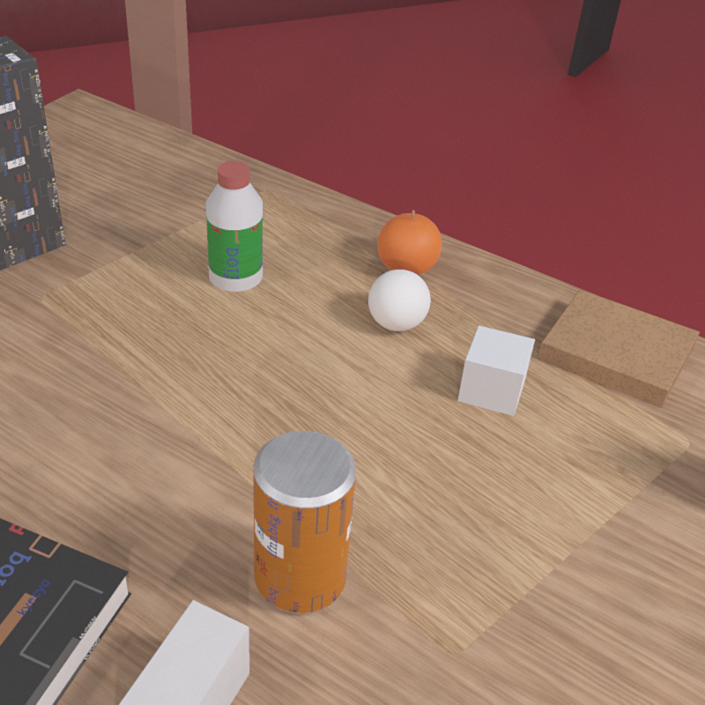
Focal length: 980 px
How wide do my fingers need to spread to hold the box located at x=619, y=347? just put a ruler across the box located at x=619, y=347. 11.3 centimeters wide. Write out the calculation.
Real size = 11.3 cm, as given
So the width is 11.3 cm.
